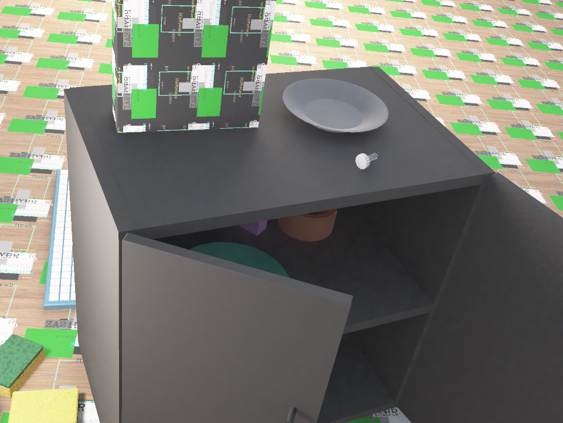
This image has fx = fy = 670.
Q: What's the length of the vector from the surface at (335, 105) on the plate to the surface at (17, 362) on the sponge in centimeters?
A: 66 centimetres
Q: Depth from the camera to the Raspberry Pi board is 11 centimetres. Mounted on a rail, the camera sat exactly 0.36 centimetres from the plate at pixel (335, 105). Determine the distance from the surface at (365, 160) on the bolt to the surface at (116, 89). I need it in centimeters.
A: 31 centimetres
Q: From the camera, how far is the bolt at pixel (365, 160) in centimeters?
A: 83.1 centimetres
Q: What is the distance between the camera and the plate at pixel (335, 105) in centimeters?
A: Roughly 95.7 centimetres. The 0.36 centimetres figure must have the wrong number or unit.
